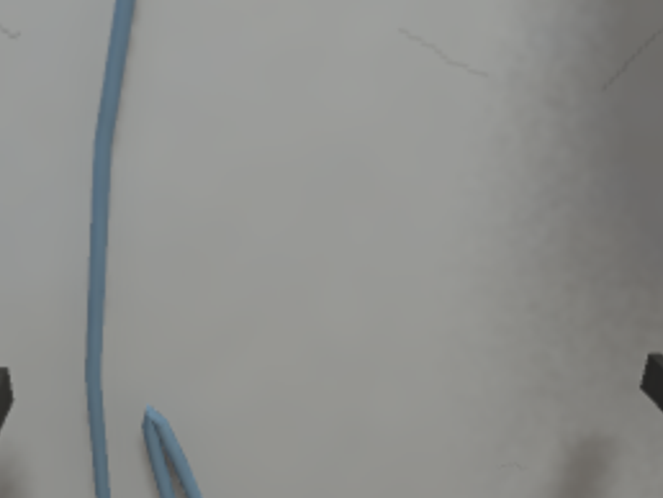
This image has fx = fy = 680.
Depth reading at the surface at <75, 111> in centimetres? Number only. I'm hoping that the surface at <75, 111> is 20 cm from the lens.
10.5
